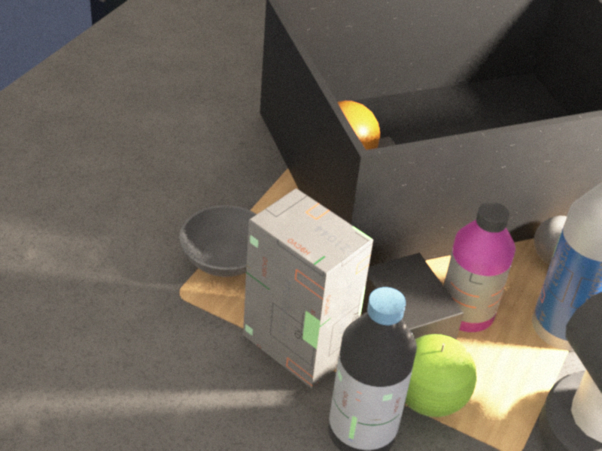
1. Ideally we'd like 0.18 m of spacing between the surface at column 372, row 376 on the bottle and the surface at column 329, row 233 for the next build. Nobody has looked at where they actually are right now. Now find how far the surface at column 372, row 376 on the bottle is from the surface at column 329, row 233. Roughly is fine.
0.14 m.
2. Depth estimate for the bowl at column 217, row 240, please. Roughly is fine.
1.13 m.
